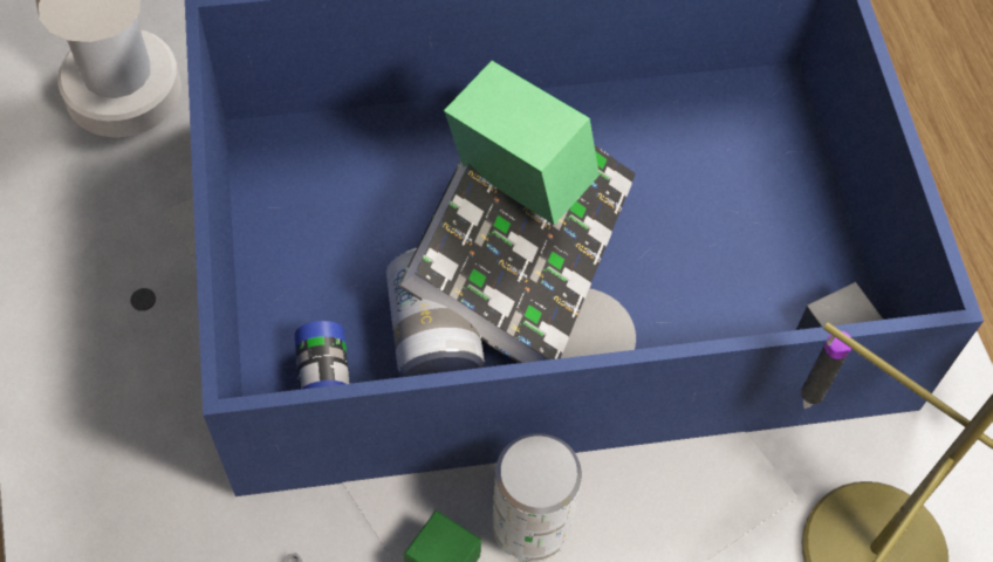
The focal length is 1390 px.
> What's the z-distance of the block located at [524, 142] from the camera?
about 44.1 in
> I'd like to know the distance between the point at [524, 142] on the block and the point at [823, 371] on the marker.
about 11.9 in
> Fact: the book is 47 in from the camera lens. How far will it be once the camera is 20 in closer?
27 in
